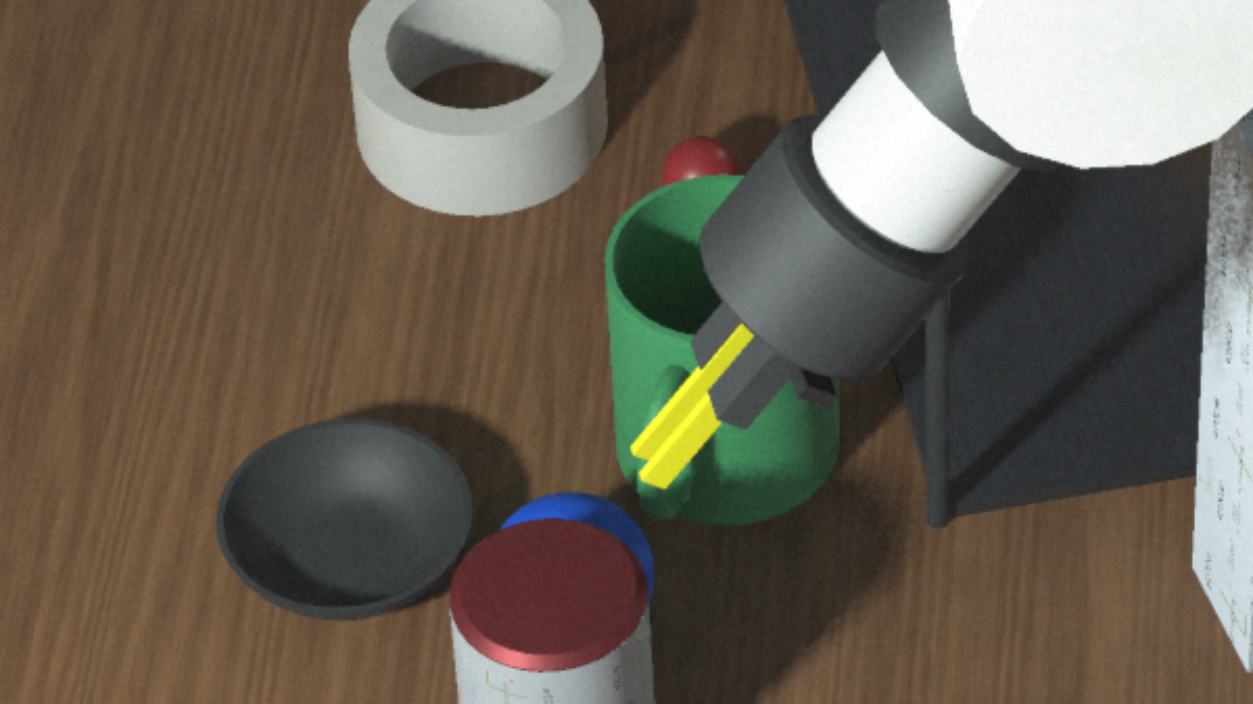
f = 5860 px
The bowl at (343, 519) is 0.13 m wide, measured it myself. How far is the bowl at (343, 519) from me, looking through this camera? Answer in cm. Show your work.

Physical size = 13.0 cm (your figure)
Edges: (216, 519), (470, 519)
Size in the image = 470 - 216 = 254 px
Distance = focal length * physical size / size in the image = 5860 * 13.0 / 254 = 299.9 cm
